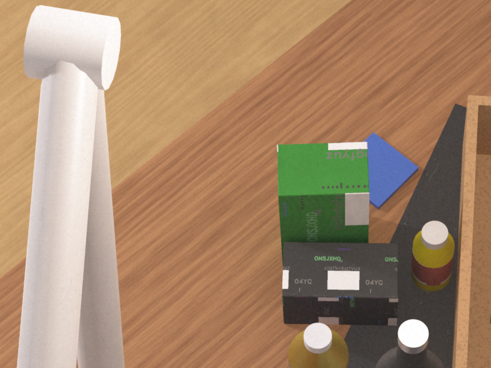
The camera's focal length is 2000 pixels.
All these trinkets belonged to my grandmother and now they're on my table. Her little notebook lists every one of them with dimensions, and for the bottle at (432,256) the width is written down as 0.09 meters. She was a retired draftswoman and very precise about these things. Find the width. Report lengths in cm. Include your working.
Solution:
Real size = 9.0 cm (your figure)
So the width is 9.0 cm.
